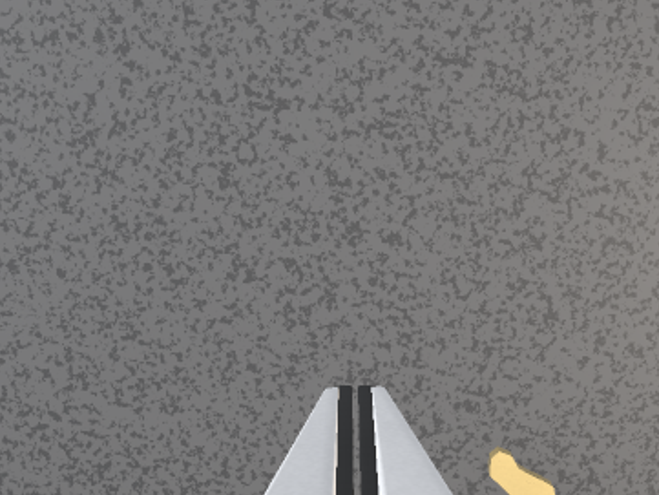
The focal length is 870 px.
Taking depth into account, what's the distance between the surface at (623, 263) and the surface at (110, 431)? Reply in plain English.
The distance from the surface at (623, 263) to the surface at (110, 431) is 12.3 cm.
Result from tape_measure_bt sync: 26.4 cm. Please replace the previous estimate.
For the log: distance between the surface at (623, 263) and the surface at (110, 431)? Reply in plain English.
The Euclidean distance from the surface at (623, 263) to the surface at (110, 431) measures 26.4 cm.
